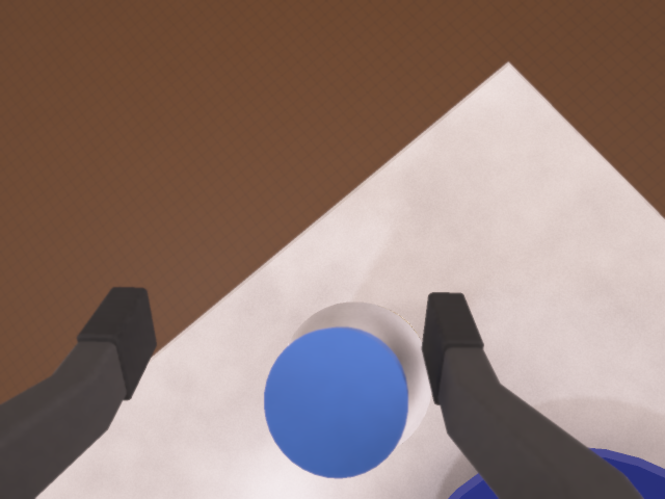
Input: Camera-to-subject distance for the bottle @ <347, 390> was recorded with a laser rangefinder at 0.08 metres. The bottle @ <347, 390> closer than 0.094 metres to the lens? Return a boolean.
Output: true
